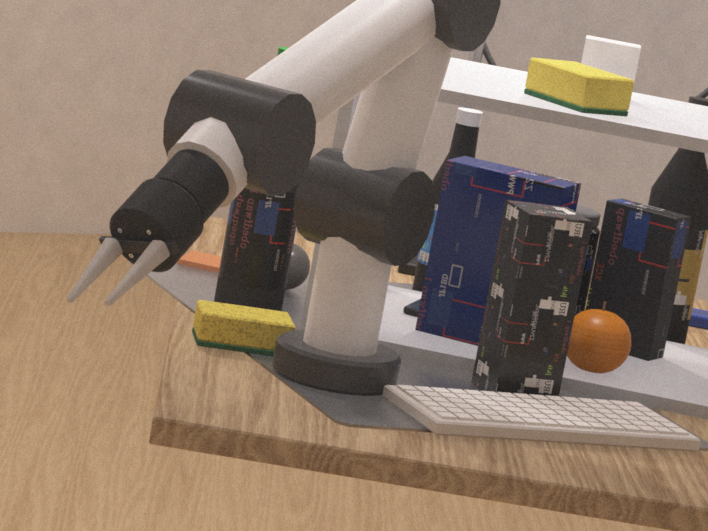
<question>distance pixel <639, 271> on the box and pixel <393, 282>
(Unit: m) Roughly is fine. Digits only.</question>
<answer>0.4</answer>
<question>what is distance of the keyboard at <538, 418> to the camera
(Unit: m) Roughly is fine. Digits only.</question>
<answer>2.8</answer>
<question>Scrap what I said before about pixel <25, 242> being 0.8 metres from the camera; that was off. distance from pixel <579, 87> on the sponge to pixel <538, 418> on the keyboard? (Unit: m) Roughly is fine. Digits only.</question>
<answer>0.4</answer>
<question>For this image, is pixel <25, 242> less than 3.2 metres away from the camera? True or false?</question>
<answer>False</answer>
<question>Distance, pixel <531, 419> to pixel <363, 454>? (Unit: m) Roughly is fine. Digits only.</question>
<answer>0.2</answer>
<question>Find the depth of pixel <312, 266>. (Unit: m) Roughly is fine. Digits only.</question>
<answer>3.1</answer>
